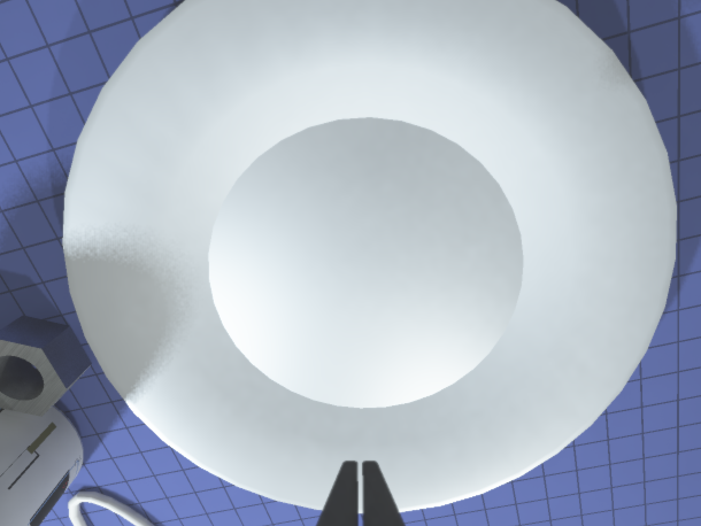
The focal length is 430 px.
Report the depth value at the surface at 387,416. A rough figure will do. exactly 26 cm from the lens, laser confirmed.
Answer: 26 cm.
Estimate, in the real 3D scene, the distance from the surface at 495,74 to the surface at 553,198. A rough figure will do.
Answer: 6 cm.
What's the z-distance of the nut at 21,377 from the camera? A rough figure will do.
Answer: 25 cm.
